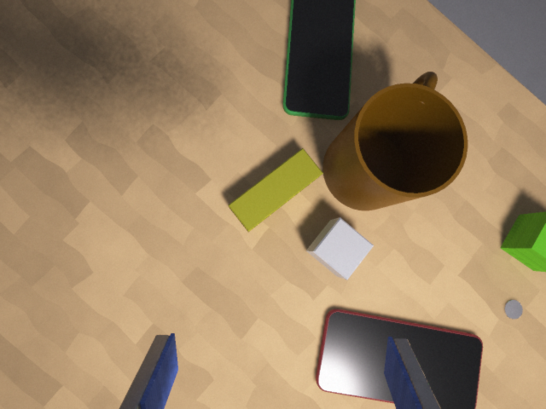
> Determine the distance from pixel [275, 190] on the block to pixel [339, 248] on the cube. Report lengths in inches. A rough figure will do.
3 in
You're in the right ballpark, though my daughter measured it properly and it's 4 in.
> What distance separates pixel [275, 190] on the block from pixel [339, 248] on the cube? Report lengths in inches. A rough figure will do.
4 in
